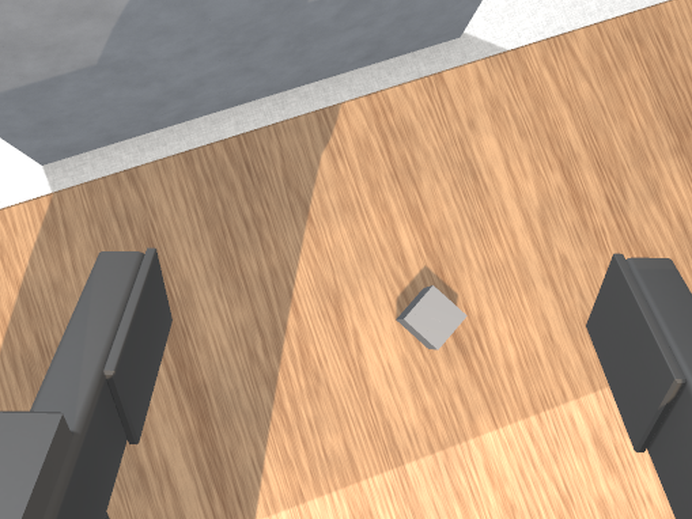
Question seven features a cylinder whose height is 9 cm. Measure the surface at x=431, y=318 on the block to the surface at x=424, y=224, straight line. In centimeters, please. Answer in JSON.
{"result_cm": 7.4}

